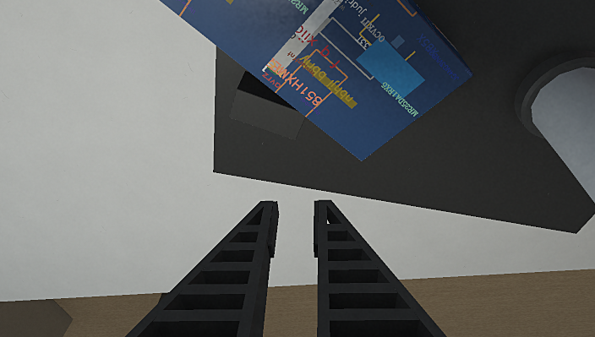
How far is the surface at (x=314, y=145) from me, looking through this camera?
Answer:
About 0.429 metres.
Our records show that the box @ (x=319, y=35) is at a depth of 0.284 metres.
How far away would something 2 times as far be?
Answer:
That would be 0.568 metres.
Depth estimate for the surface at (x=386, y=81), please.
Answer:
0.303 metres.
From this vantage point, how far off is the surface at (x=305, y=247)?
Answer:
That's 0.546 metres.
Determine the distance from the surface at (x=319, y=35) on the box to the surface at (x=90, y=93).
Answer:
I get 0.275 metres.
